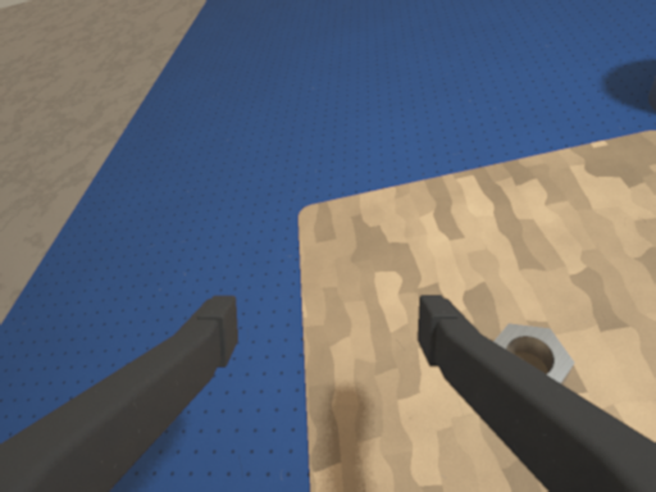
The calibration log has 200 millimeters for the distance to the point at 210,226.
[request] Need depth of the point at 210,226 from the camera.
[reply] 200 millimeters.
